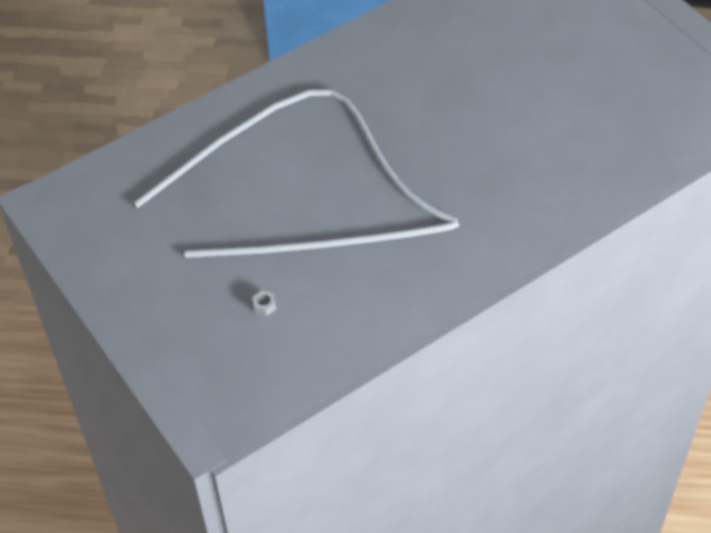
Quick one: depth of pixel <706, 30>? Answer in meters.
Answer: 0.736 m
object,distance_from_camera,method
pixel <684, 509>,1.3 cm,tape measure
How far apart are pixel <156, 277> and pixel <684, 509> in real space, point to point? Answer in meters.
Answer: 0.75 m
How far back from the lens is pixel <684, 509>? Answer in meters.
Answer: About 1.256 m, going by the photo. Is 1.3 cm a typo?
